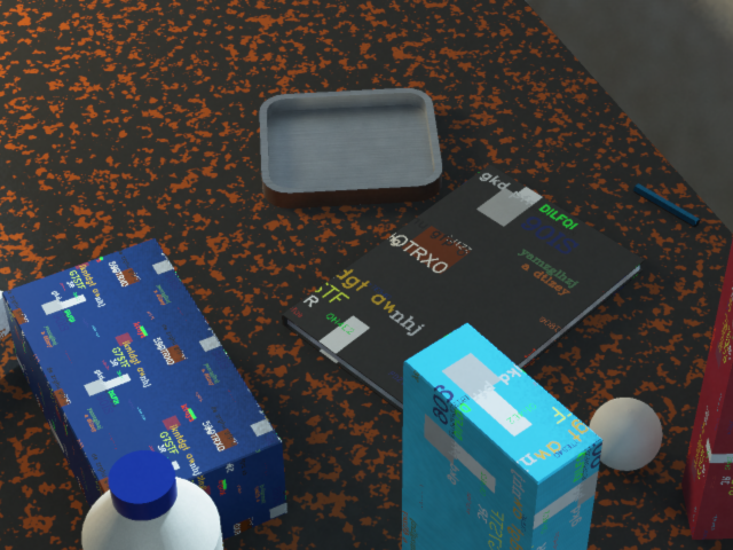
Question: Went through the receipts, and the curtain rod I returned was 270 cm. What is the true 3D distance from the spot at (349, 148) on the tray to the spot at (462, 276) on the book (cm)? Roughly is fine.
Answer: 14 cm

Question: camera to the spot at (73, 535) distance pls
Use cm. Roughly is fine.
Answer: 87 cm

